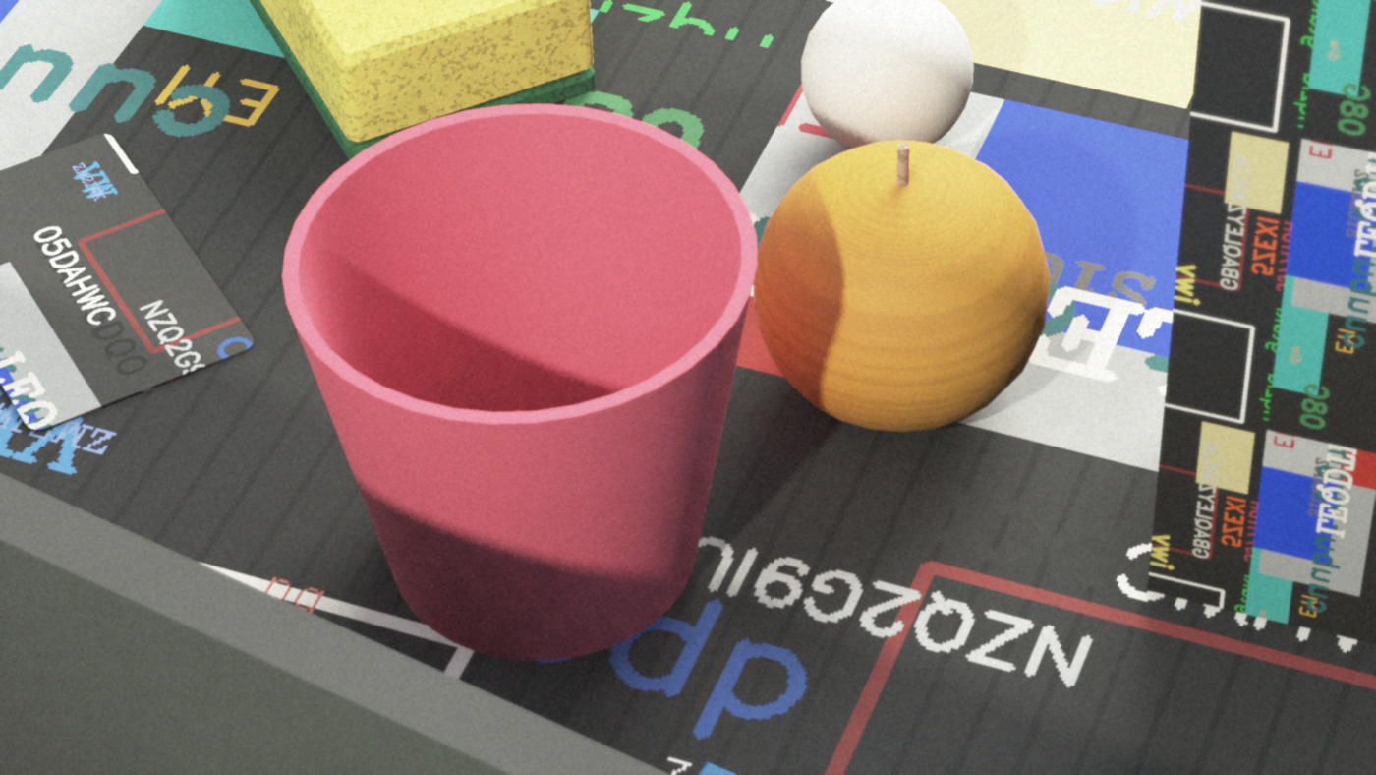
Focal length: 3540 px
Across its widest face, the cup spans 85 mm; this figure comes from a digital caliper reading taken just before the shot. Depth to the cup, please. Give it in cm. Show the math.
Real size: about 8.5 cm, as given
Edges: (345, 452), (750, 293)
Size in pixels = sqrt((750 - 345)^2 + (452 - 293)^2) = 435 px
Depth = focal length * real size / size in pixels = 3540 * 8.5 / 435 = 69.2 cm
